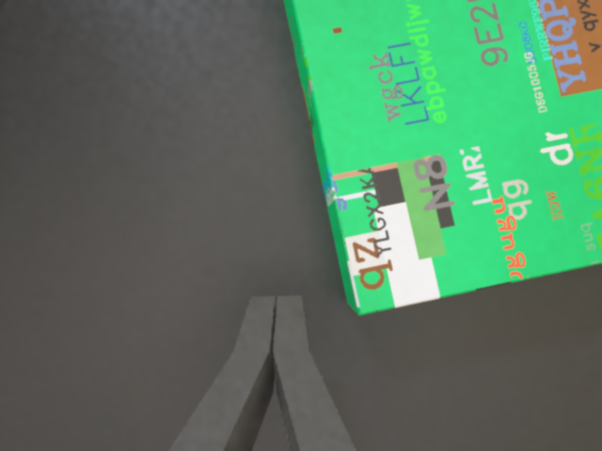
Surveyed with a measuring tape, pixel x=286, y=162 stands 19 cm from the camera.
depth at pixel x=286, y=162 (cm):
19
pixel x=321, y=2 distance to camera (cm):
16
